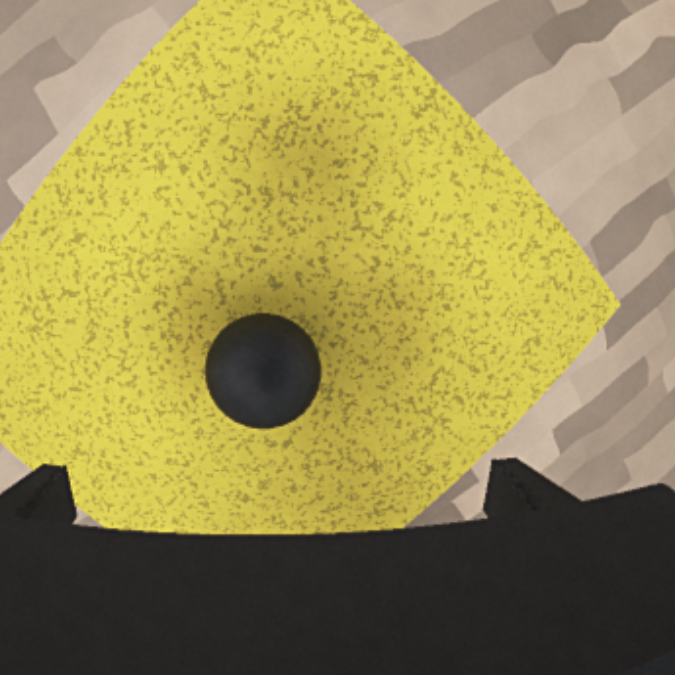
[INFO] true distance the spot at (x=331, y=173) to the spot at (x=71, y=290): 15.4 cm
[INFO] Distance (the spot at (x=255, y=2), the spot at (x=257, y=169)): 9 cm
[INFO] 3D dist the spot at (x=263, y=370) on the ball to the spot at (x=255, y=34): 16.9 cm
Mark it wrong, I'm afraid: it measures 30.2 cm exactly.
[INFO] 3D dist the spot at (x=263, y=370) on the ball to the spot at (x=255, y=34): 30.2 cm
